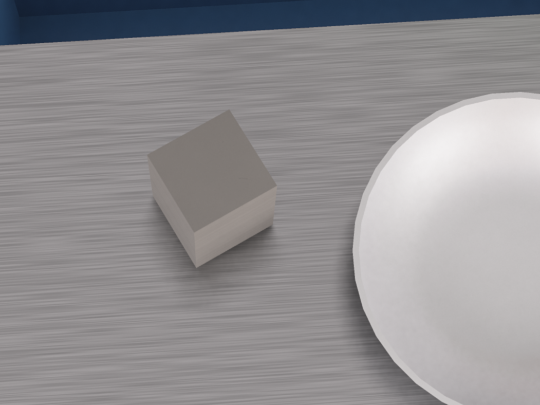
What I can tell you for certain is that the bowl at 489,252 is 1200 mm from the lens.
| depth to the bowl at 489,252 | 1200 mm |
